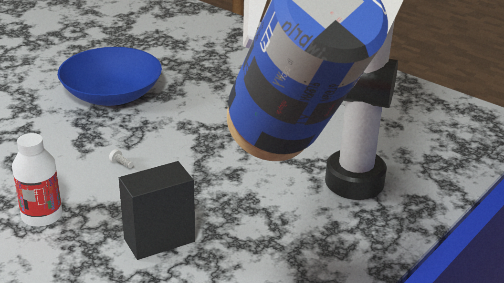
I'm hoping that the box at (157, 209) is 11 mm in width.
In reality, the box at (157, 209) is 89 mm wide.
